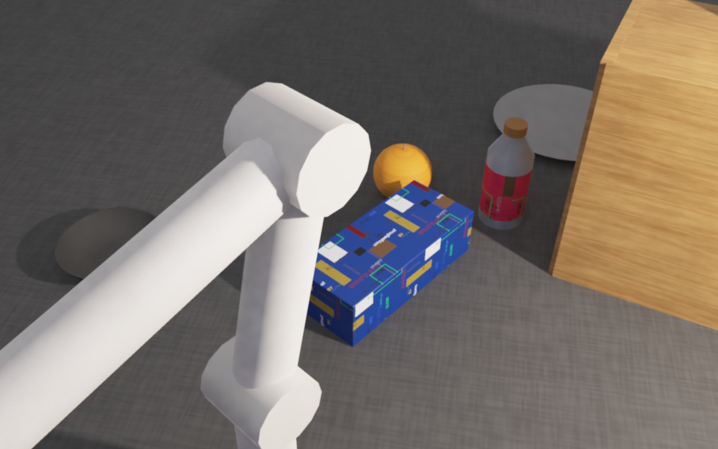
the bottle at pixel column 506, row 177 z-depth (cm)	96.7
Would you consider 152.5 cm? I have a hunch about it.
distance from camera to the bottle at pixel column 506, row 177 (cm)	96.7
